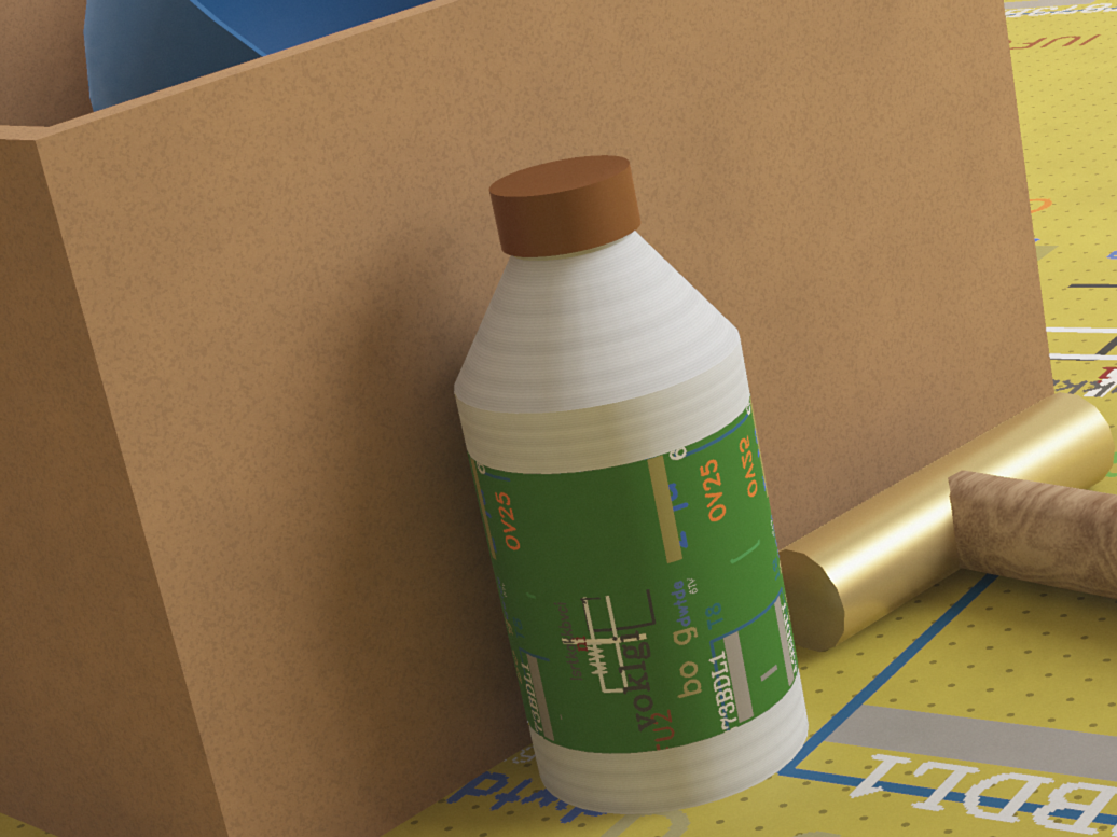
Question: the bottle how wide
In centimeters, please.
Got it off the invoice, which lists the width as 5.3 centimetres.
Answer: 5.3 centimetres

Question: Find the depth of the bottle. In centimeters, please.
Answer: 42.7 centimetres

